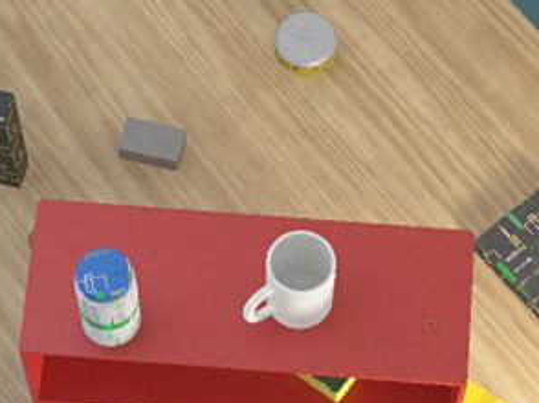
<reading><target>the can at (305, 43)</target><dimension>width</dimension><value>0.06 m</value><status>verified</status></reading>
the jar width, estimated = 0.04 m
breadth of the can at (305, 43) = 0.06 m
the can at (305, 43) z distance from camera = 2.14 m
